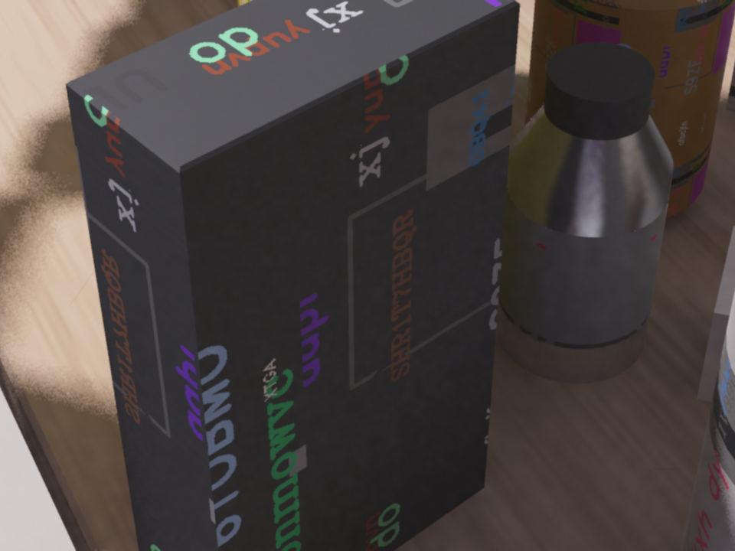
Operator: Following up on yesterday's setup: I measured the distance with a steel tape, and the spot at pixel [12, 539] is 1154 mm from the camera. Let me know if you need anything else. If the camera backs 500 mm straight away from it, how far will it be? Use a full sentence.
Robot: That comes to 1654 mm.
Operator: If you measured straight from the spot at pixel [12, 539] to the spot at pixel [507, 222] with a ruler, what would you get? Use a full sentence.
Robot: The distance from the spot at pixel [12, 539] to the spot at pixel [507, 222] is 860 mm.
